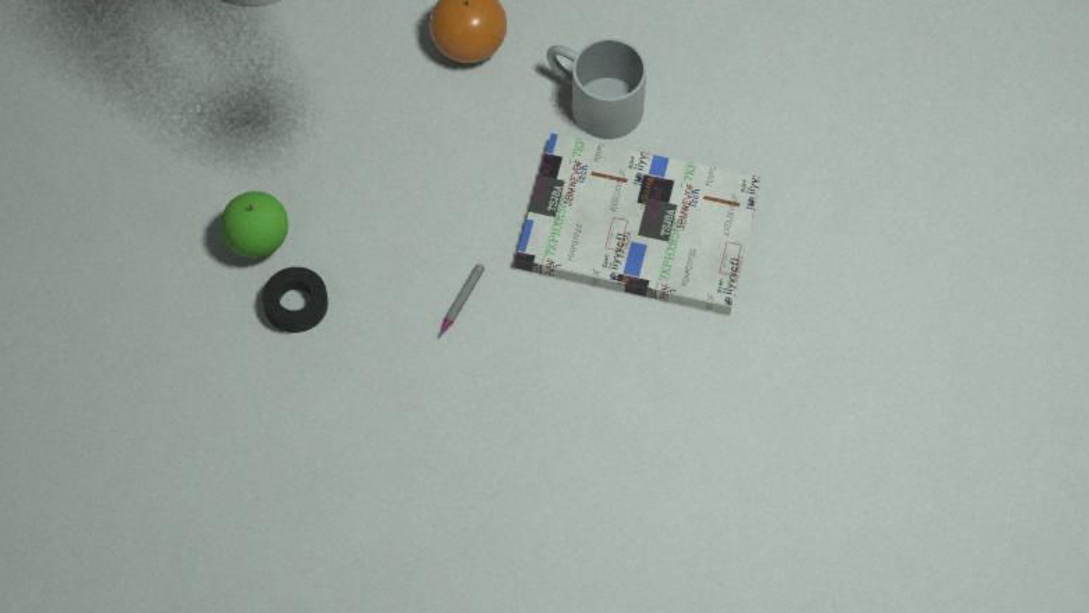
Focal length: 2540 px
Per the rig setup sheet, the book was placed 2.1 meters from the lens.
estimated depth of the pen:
2.07 meters
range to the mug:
2.18 meters
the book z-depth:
2.1 meters
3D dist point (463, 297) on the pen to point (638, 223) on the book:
0.16 meters
